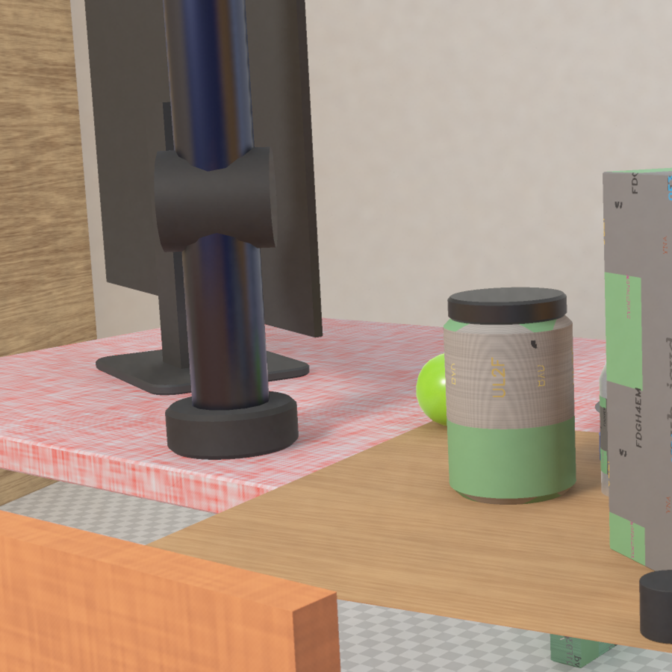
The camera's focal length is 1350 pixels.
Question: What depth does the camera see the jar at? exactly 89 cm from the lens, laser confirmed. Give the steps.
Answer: Distance = 89.0 cm (as stated)
No estimate is needed, so the answer is 89.0 cm.
